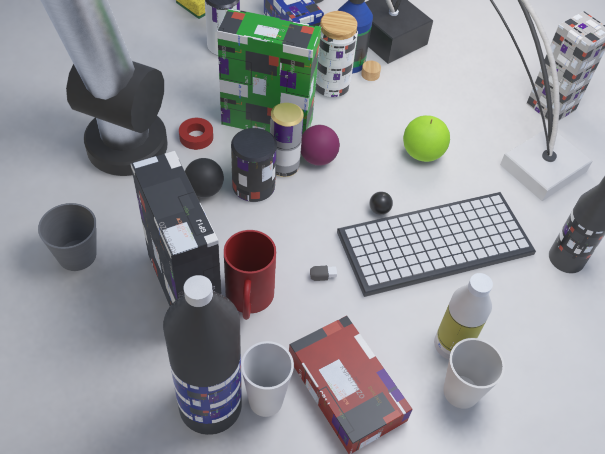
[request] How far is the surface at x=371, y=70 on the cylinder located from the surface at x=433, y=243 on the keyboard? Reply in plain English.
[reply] I'd say 0.41 m.
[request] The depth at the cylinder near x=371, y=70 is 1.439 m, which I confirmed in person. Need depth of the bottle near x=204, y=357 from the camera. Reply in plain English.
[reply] The camera is 0.827 m from the bottle near x=204, y=357.
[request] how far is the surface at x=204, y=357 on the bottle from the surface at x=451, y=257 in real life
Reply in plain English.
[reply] It comes to 0.513 m.
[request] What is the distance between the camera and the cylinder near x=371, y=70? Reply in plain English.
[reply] No need to estimate: it's 1.439 m.
